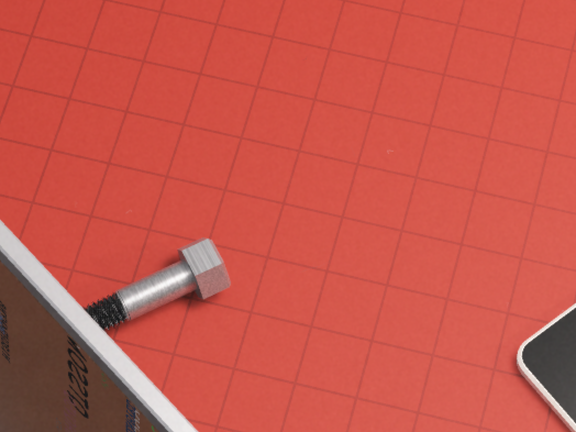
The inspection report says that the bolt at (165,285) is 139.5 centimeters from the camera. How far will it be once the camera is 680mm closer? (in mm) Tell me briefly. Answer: Going by the figure you gave, it's 715mm.
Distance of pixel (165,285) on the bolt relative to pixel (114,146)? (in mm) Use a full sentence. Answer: The distance from pixel (165,285) on the bolt to pixel (114,146) is 116mm.
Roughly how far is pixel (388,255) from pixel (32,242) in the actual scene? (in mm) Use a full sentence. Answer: In the real scene, pixel (388,255) and pixel (32,242) are separated by 221mm, point to point.
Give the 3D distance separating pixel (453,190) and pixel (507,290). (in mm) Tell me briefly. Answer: The 3D distance between pixel (453,190) and pixel (507,290) comes to 75mm.
